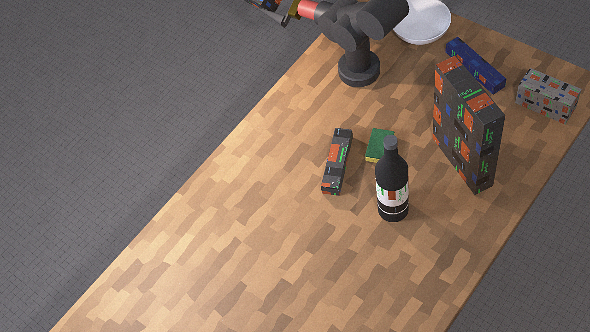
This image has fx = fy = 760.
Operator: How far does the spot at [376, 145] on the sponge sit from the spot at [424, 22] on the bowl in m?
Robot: 0.46 metres
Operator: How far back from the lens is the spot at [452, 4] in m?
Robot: 3.15 metres
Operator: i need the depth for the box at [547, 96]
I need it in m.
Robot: 1.91 metres
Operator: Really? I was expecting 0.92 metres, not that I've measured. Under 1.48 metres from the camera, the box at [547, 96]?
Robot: No
